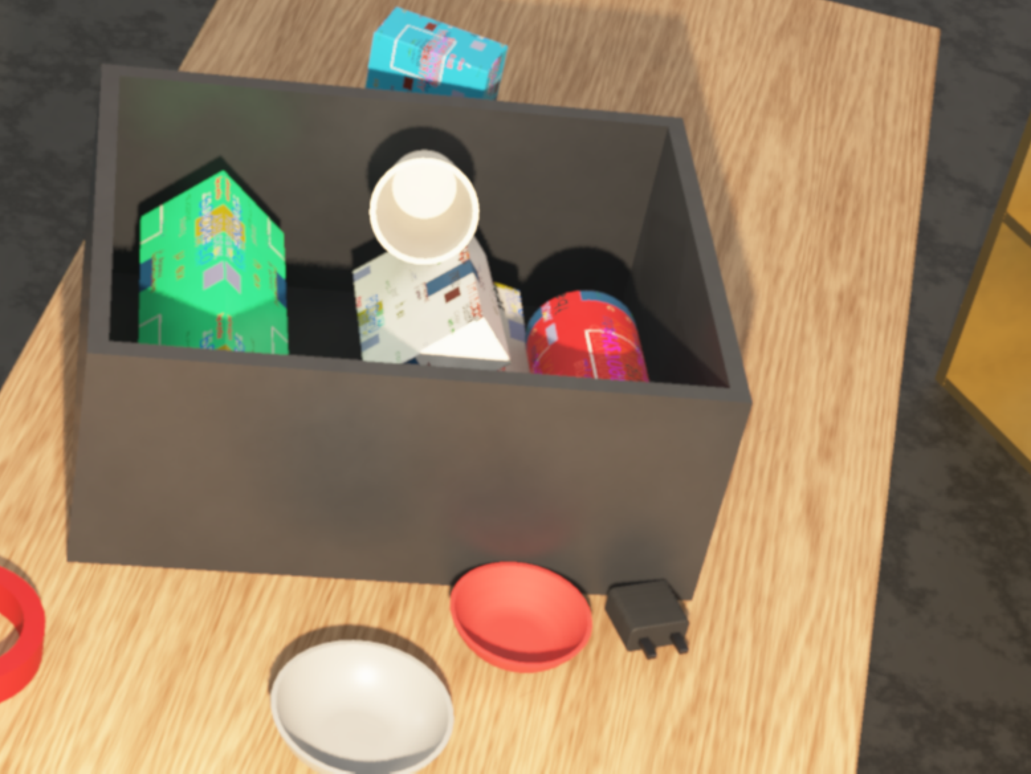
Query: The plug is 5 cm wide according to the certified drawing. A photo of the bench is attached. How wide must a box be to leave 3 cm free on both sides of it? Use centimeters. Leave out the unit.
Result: 11
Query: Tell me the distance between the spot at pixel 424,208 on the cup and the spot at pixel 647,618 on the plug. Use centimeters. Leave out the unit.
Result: 36
